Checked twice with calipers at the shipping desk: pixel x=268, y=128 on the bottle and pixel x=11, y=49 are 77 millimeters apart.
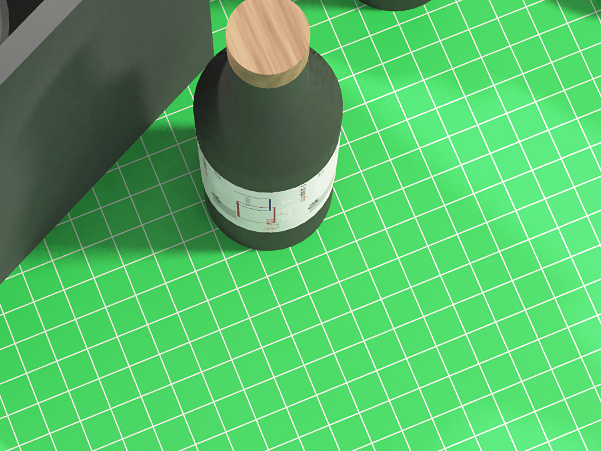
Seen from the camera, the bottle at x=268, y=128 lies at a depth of 571 millimeters.
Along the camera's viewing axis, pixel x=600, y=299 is 688 millimeters out.
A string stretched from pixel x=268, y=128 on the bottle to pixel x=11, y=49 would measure 77 millimeters.
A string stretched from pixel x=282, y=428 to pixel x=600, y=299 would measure 115 millimeters.
